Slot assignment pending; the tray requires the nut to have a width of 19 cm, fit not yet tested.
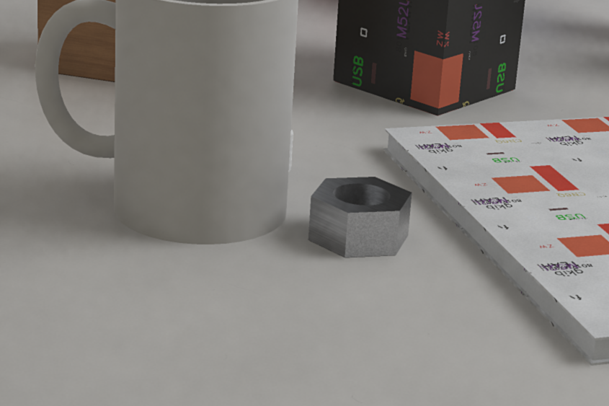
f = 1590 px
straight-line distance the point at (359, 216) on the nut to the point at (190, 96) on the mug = 8.5 cm
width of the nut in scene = 4.2 cm
